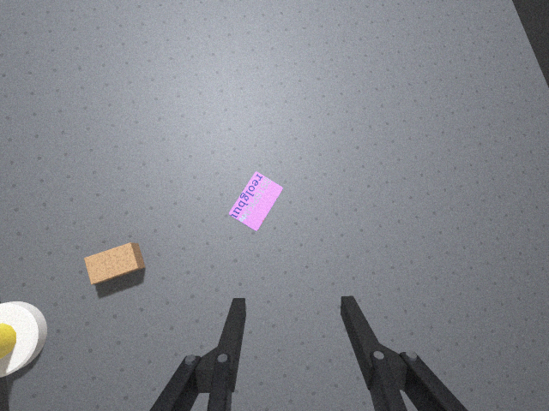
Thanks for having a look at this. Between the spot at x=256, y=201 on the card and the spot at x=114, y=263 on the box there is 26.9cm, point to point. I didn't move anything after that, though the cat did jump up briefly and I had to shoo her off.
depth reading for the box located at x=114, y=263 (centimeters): 45
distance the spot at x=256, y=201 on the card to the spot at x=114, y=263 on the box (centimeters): 26.9
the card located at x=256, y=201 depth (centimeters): 54.4
